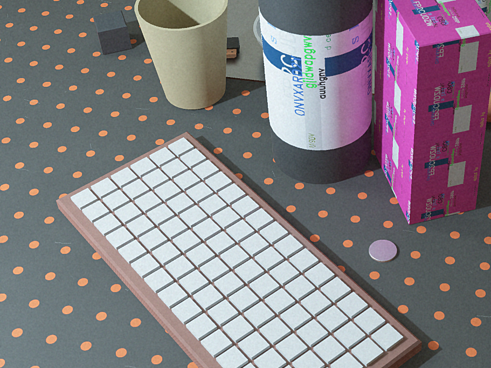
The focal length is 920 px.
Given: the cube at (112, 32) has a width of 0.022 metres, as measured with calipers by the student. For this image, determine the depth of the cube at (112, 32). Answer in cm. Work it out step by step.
Actual span = 2.2 cm (given)
Opposite edges: (97, 36), (127, 28)
Span in pixels = √((127 - 97)² + (36 - 28)²) = 31 px
Depth = focal length × actual span / span in pixels = 920 × 2.2 / 31 = 65.3 cm
